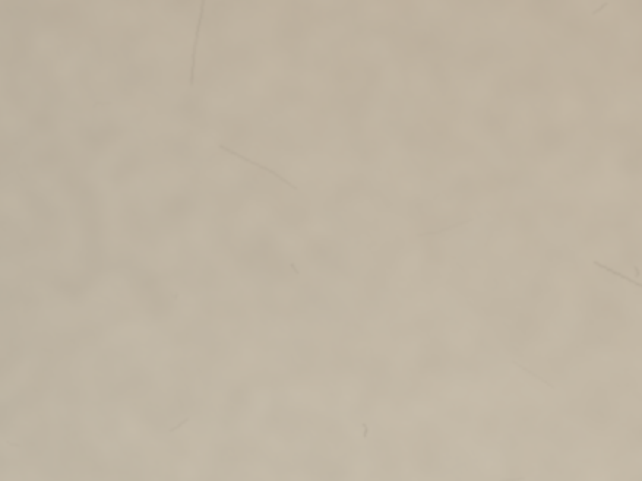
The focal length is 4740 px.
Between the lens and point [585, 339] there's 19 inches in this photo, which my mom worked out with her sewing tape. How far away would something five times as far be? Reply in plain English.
It works out to 95 inches.
